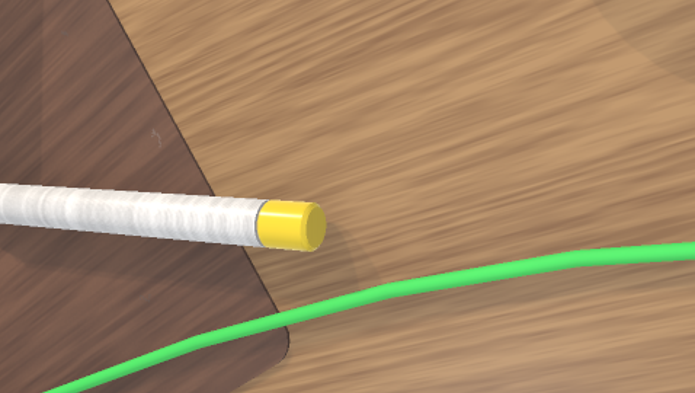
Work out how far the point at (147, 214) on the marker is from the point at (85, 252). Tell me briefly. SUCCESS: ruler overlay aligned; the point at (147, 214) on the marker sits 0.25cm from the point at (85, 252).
It looks closer to 4cm, so I'd double-check that 0.25cm.
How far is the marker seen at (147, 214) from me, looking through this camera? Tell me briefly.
Around 20.3cm.
